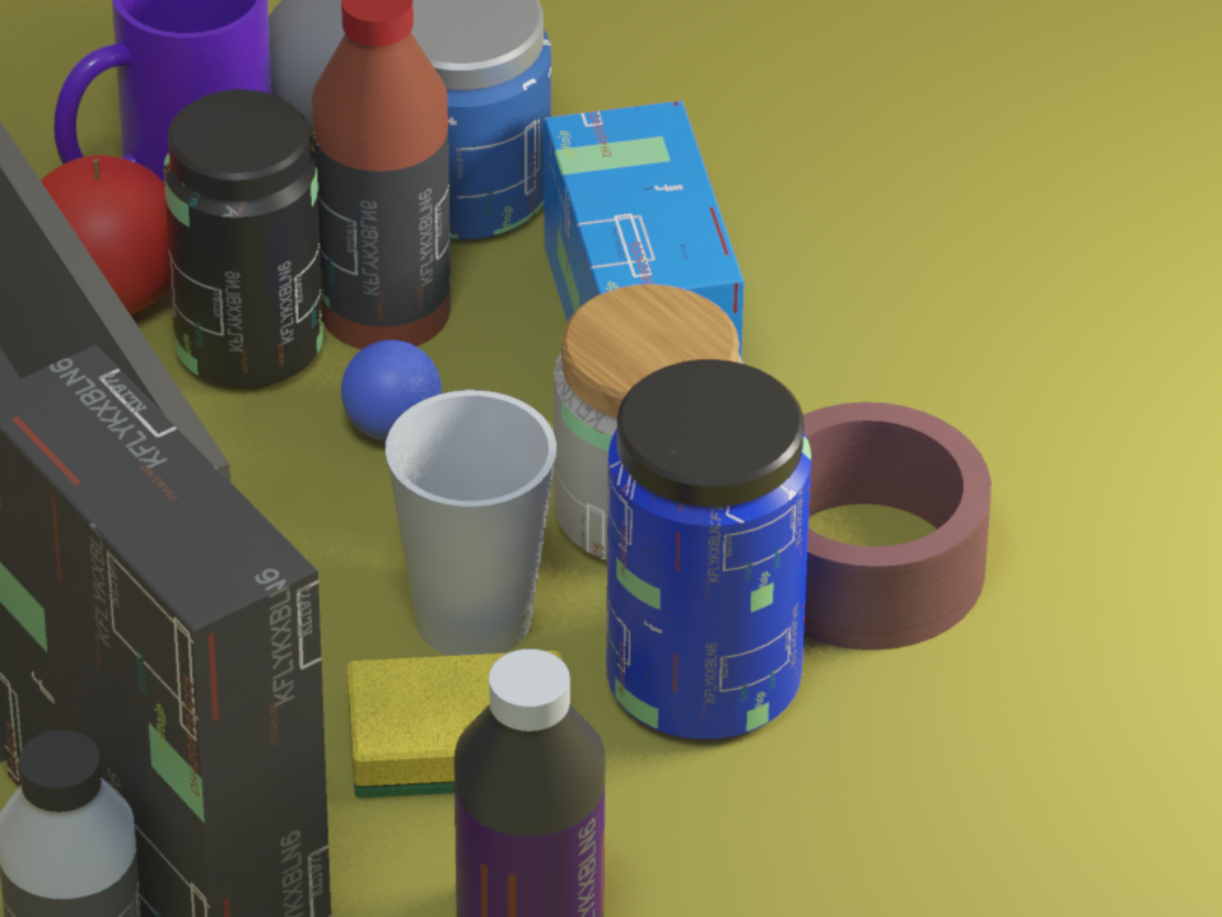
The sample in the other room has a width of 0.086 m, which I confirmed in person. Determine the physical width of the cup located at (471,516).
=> Approximately 0.06 m.
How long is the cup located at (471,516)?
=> Maybe 0.11 m.
